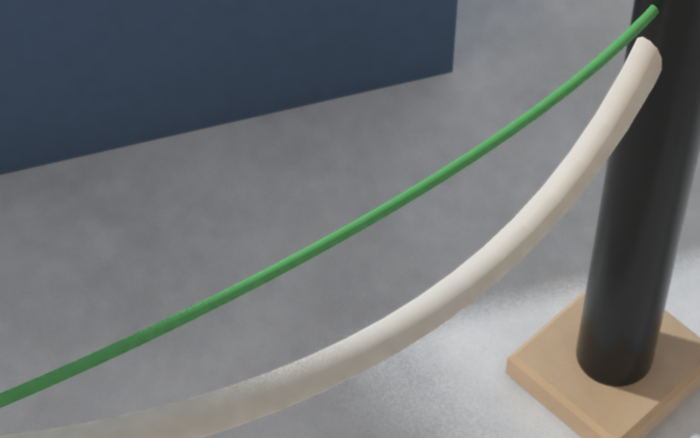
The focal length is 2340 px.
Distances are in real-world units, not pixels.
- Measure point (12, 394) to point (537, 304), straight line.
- 389 mm
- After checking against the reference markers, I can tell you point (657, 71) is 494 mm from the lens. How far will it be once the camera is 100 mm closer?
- 394 mm
